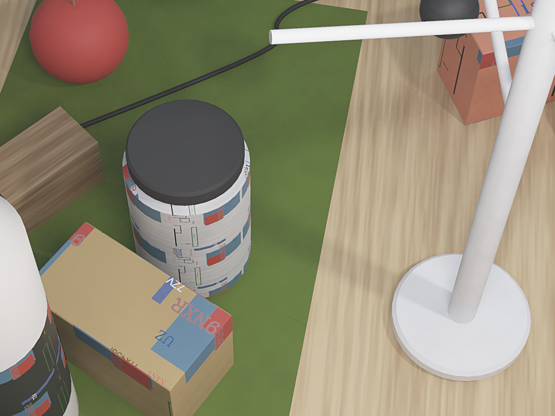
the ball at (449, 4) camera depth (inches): 31
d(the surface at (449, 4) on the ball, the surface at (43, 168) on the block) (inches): 13
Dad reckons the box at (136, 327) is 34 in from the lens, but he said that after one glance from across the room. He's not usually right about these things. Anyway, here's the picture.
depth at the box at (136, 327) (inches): 33
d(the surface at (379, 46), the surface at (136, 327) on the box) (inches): 15
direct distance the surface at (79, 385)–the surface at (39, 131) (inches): 8
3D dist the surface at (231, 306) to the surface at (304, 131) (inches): 7
